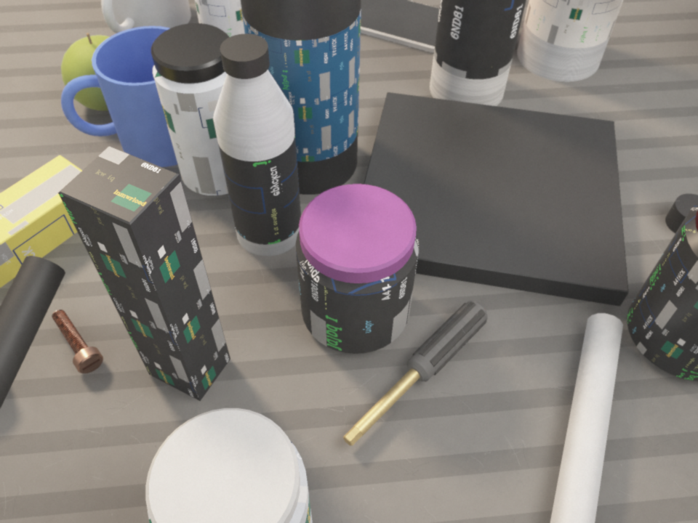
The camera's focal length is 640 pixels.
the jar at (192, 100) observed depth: 481 mm.
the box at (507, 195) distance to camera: 545 mm.
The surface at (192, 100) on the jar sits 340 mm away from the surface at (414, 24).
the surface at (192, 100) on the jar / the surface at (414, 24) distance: 340 mm.
